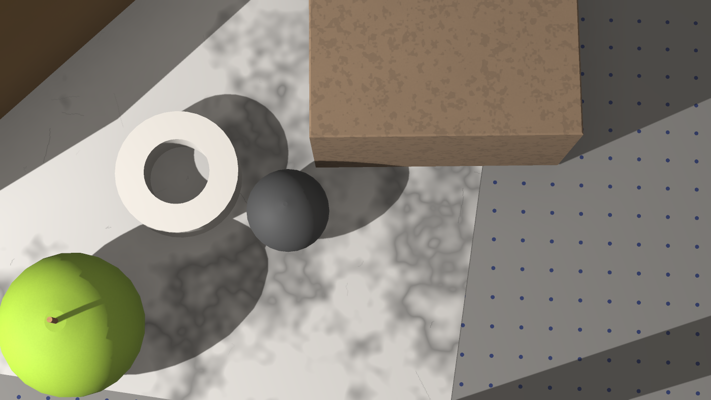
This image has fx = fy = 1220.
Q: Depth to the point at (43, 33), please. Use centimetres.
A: Maybe 57.4 cm.
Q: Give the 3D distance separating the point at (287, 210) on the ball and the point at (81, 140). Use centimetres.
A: About 12.1 cm, straight-line.
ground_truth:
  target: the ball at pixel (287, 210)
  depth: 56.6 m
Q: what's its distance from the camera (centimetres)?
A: 56.6 m can't be right. It looks like about 56.6 cm.
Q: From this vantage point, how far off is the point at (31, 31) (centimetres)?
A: It's about 56.2 cm away.
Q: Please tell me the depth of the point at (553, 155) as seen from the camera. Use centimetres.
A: Maybe 58.2 cm.
